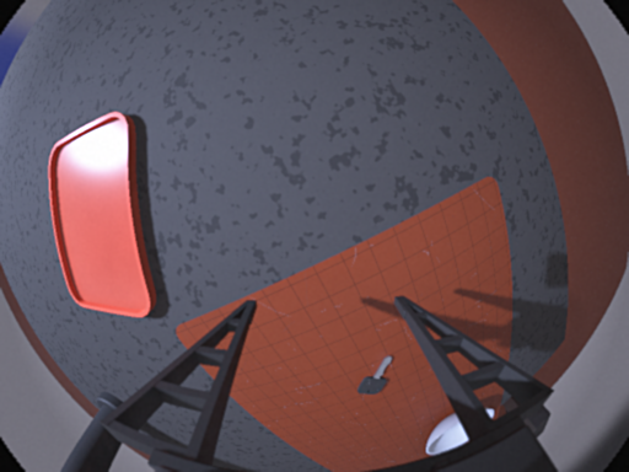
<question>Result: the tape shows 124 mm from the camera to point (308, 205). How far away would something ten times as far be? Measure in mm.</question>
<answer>1240 mm</answer>
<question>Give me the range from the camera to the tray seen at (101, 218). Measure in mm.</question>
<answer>about 117 mm</answer>
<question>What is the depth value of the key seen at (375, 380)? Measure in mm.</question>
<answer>about 152 mm</answer>
